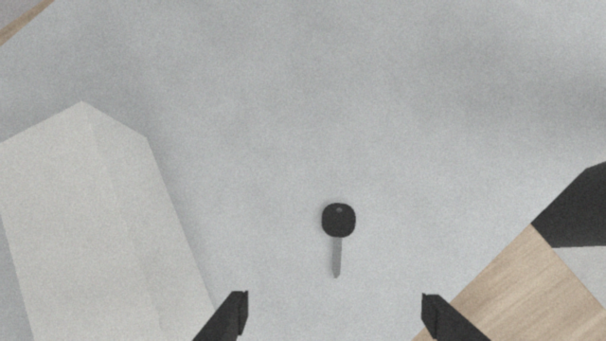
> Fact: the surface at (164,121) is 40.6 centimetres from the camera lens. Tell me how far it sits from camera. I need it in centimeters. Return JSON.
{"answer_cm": 40.6}
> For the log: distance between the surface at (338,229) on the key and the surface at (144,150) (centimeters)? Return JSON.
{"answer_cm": 20.7}
